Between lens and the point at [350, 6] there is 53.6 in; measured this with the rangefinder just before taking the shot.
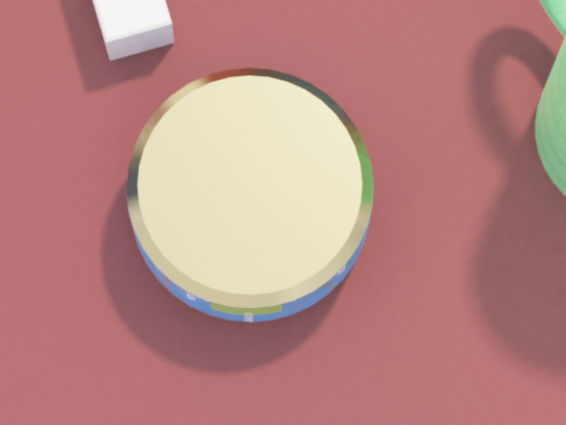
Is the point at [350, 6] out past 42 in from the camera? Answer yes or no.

yes

